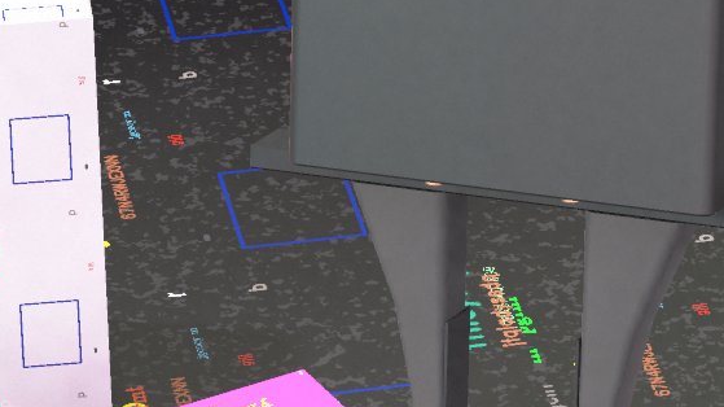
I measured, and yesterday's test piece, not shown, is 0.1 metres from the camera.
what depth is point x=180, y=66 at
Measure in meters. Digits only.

2.4

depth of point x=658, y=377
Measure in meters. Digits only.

2.21

